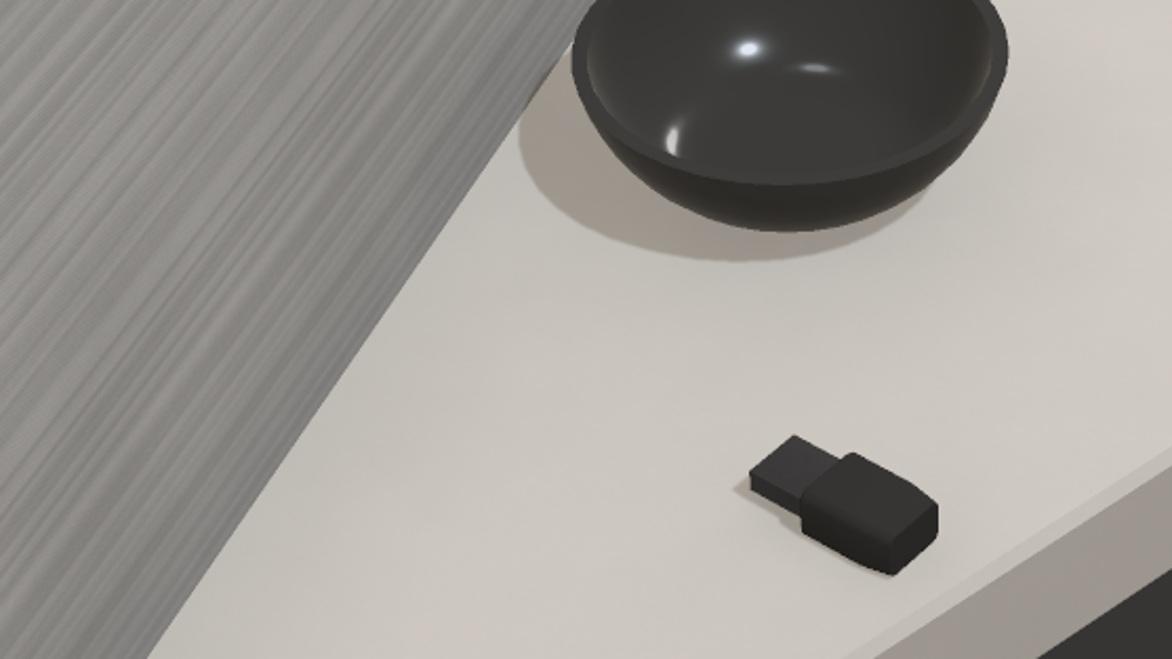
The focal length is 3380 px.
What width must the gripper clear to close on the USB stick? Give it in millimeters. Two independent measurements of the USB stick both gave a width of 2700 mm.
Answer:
Roughly 16 mm. The 2700 mm figure must have the wrong number or unit.
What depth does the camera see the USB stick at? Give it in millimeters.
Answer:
Around 558 mm
